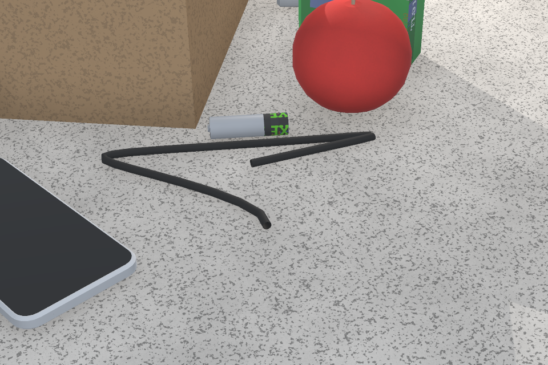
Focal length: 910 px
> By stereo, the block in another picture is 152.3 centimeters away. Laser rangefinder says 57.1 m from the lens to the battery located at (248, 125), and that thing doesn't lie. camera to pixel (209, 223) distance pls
Roughly 50.3 centimeters.
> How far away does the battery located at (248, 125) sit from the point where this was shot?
I think there's been a mix-up: it looks like 57.1 centimeters, not 57.1 m.
